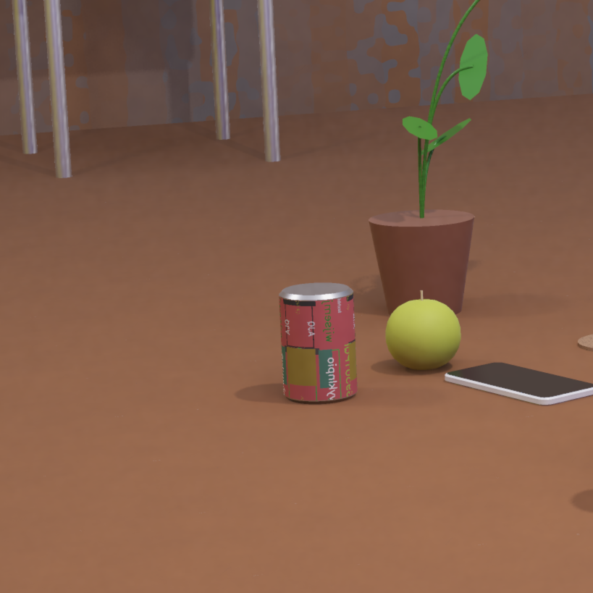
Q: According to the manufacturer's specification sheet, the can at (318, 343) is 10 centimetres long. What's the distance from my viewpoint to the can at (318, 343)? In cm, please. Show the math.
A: True span = 10.0 cm (given)
Edge pixels: (315, 283), (321, 403)
Span in pixels = sqrt((321 - 315)^2 + (403 - 283)^2) = 120 px
Focal length ≈ 2230 px
Depth = focal length * true span / span in pixels = 2230 * 10.0 / 120 = 185.8 cm
